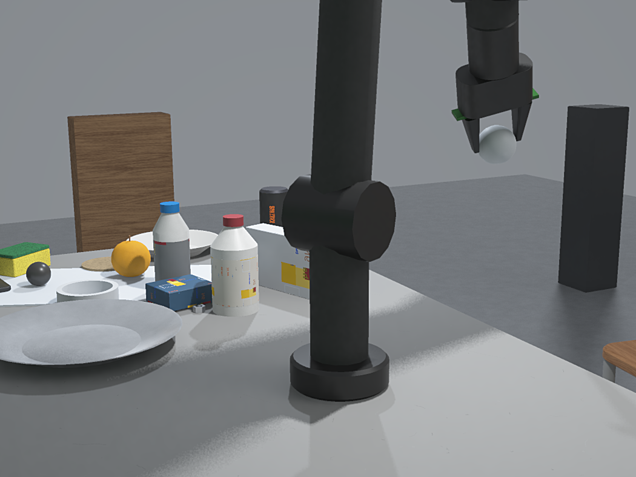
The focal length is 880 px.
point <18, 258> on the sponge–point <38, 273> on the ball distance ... 10 cm
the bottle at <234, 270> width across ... 7 cm
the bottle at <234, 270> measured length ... 15 cm
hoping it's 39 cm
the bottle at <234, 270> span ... 15 cm
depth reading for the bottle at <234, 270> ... 126 cm
